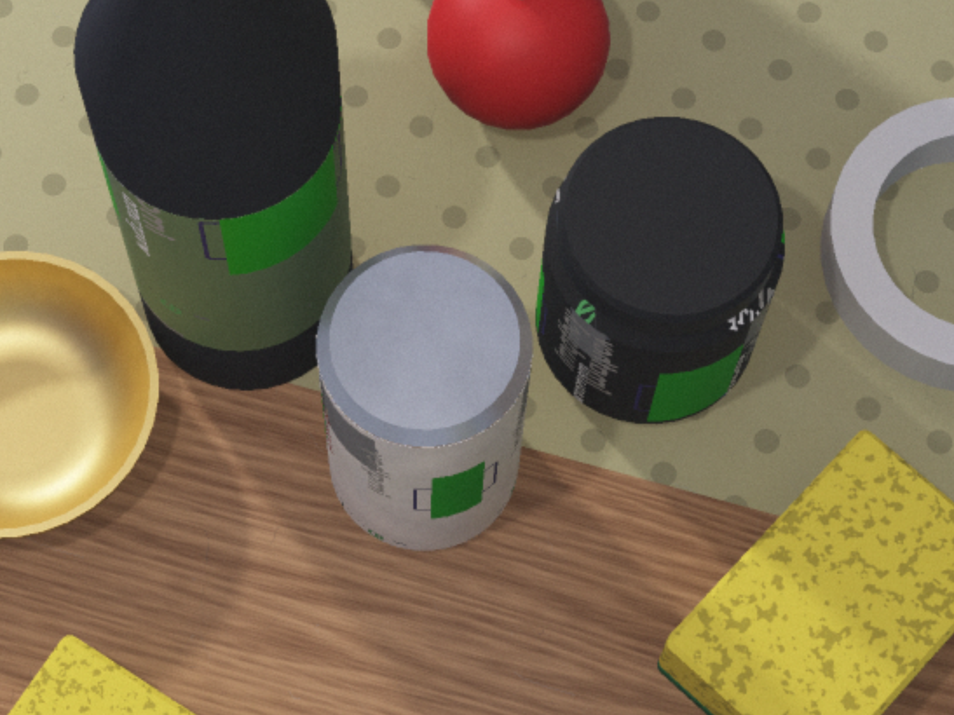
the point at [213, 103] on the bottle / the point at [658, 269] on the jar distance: 17.2 centimetres
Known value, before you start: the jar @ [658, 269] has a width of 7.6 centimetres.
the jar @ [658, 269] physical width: 7.6 centimetres
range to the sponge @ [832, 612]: 77.8 centimetres
